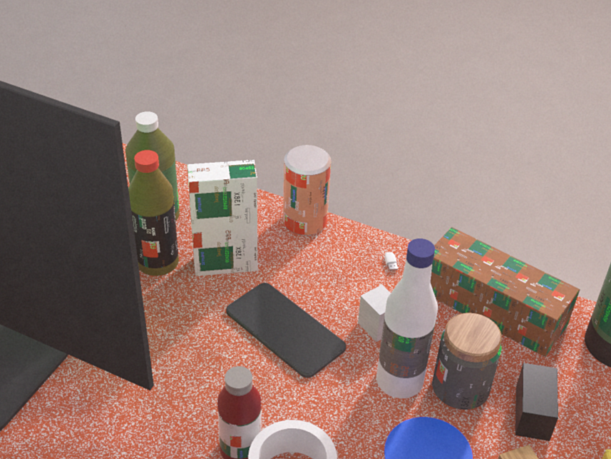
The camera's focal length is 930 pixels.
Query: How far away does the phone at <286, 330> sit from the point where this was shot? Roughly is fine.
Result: 122 cm
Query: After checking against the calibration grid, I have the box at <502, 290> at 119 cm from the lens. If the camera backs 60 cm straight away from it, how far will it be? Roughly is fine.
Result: 179 cm
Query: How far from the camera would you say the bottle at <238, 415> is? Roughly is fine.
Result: 101 cm
